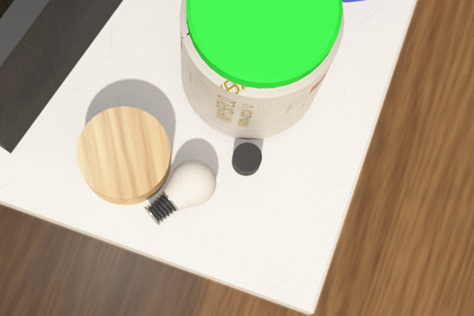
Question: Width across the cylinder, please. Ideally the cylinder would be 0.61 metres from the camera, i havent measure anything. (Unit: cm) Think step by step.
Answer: Depth ≈ 59.7 cm
Endpoints: (82, 176), (167, 134)
Size in the image = √((167 − 82)² + (176 − 134)²) = 95 px
Focal length ≈ 1090 px
True size = depth × size in the image ÷ focal length = 59.7 × 95 ÷ 1090 = 5.2 cm
